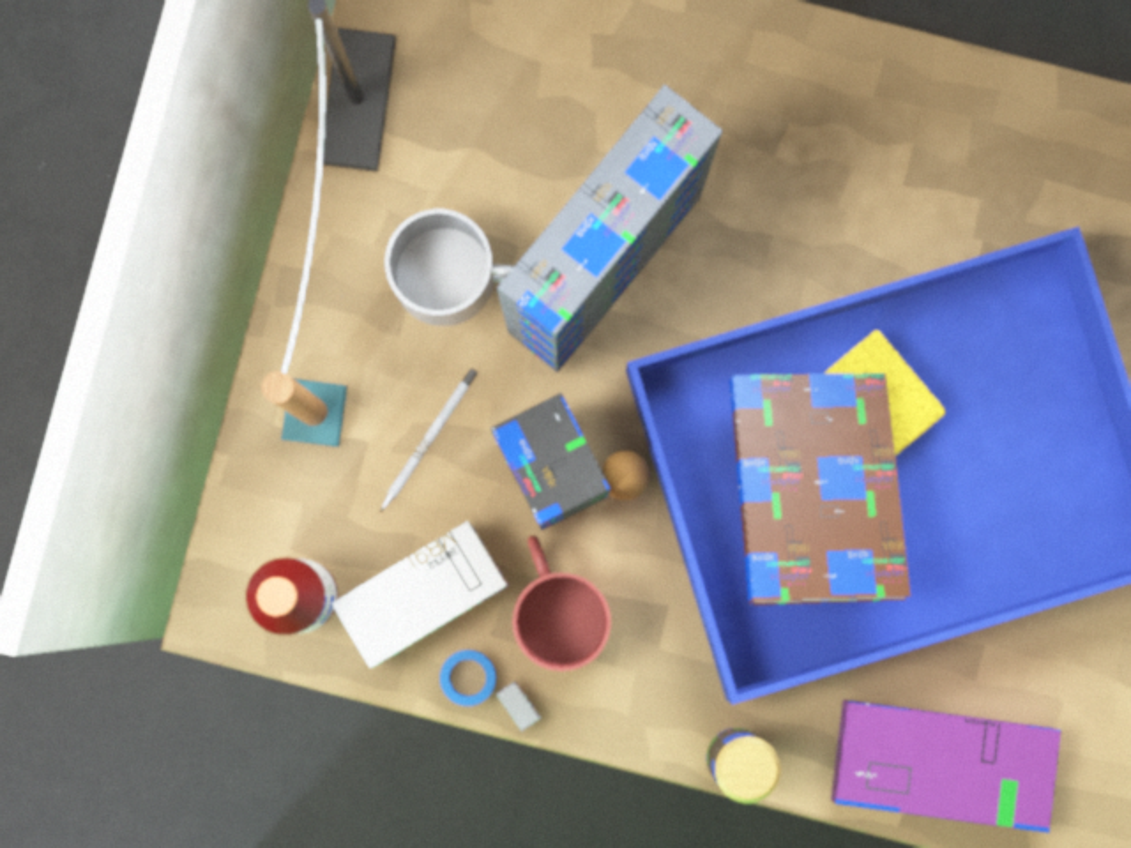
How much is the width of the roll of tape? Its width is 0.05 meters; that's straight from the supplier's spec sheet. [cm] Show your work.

Real size: about 5.0 cm, as given
Answer: 5.0 cm
